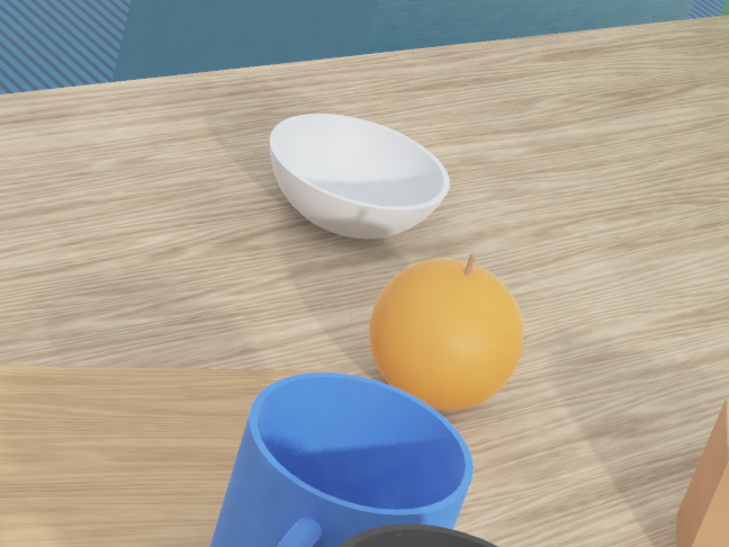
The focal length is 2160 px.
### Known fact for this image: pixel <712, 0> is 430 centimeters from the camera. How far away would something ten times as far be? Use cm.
That comes to 4300 centimeters.

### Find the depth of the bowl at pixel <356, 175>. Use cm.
Depth: 112.7 centimeters.

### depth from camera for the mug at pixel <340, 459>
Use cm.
The depth is 84.7 centimeters.

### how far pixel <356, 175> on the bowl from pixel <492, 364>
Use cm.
It comes to 21.4 centimeters.

